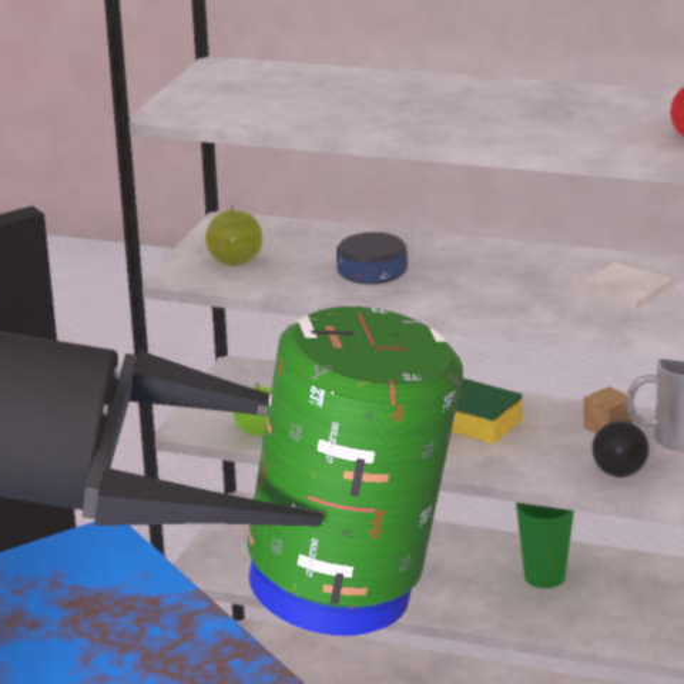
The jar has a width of 76 millimeters.
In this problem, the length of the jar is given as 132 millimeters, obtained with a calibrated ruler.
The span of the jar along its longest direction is 132 millimeters.
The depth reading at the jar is 835 millimeters.
